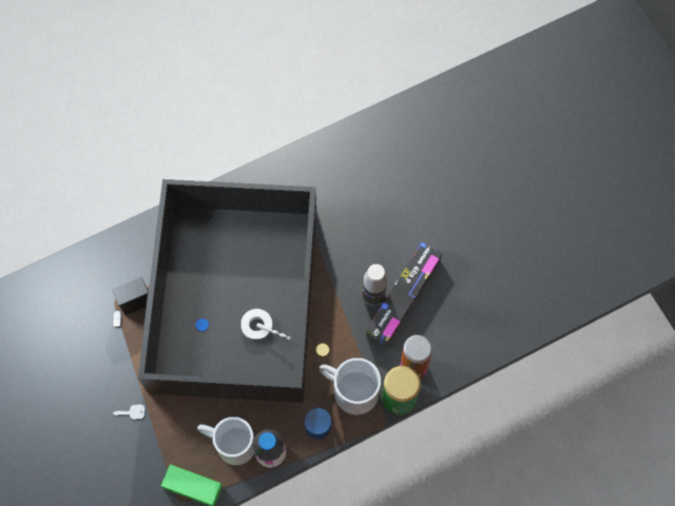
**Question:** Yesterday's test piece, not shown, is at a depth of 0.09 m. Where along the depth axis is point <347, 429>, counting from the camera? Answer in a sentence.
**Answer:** Point <347, 429> has a depth from the camera of 2.18 m.

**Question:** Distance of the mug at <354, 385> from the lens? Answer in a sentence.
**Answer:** The mug at <354, 385> sits 2.21 m from the camera.

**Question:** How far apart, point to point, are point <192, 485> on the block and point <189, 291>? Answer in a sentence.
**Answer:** Between point <192, 485> on the block and point <189, 291>, the distance is 0.39 m.

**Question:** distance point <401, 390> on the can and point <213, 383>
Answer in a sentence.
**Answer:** The vector from point <401, 390> on the can to point <213, 383> has a length of 0.34 m.

